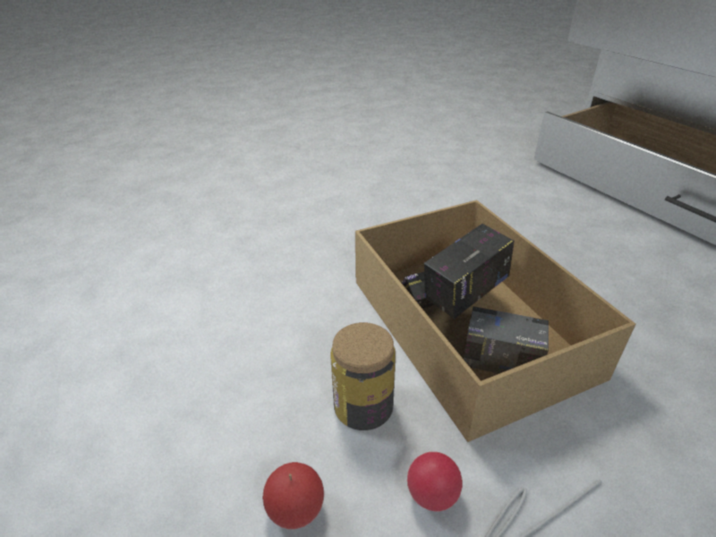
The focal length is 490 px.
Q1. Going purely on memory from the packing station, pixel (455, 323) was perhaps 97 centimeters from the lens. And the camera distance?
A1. I'd say 85.1 centimeters.

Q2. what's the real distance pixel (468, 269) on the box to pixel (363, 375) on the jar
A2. It's about 22.7 centimeters.

